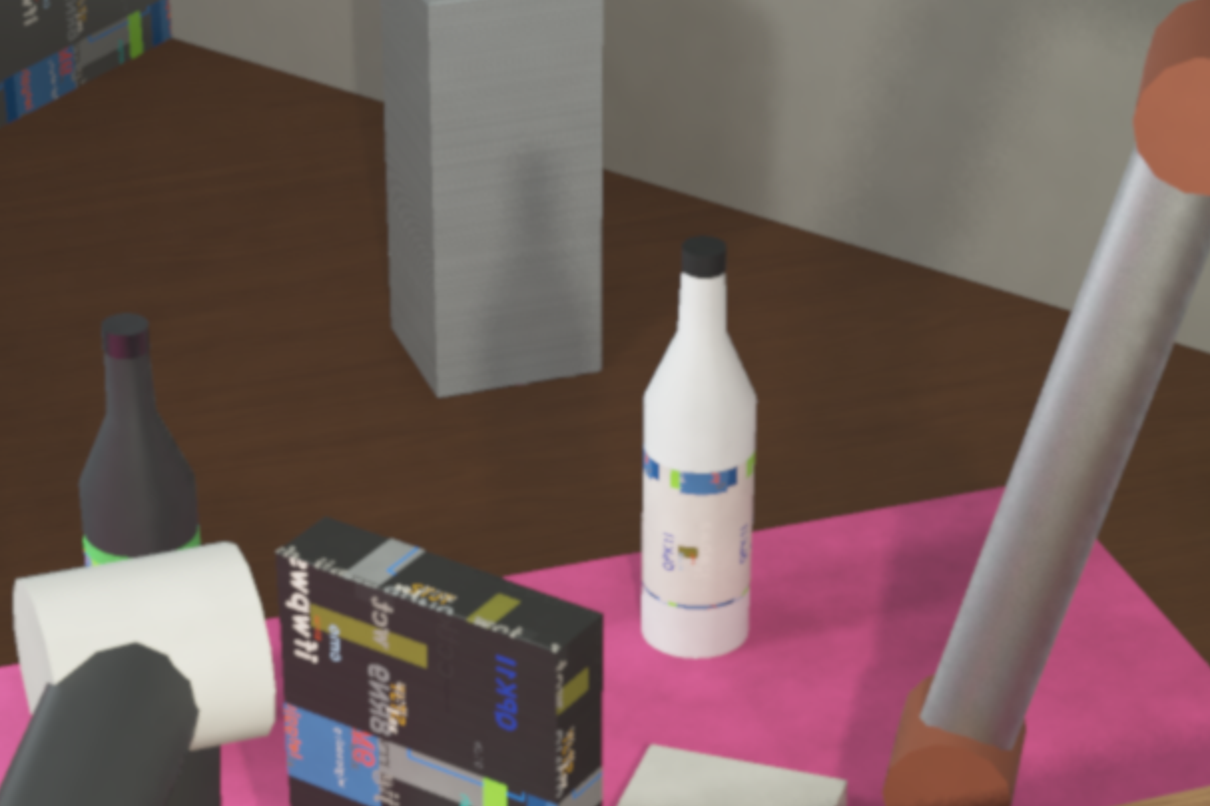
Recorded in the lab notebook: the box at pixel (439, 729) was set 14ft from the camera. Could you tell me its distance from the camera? 14ft
